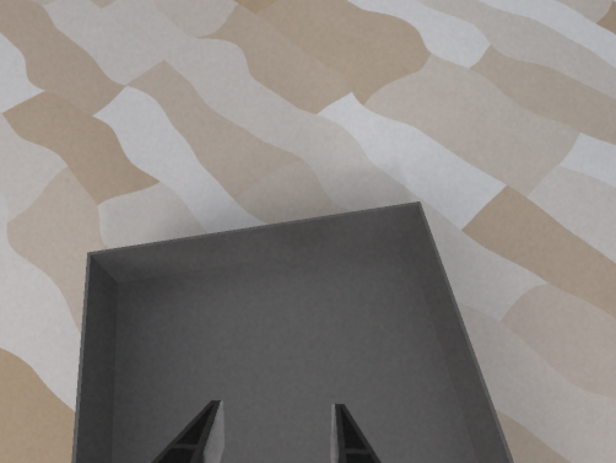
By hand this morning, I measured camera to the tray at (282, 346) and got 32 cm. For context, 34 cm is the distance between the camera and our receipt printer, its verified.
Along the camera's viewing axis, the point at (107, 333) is 30.9 cm out.
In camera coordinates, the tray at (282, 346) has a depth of 32 cm.
